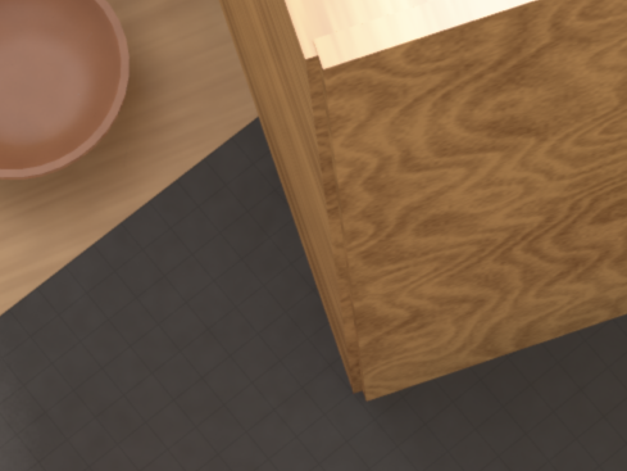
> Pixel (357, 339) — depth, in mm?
1169 millimeters or so.
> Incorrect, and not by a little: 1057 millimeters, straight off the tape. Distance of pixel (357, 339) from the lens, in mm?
From what you told me, 1057 millimeters.
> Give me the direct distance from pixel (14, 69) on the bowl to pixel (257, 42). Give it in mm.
It comes to 182 millimeters.
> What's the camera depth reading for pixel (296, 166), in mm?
The camera is 1008 millimeters from pixel (296, 166).
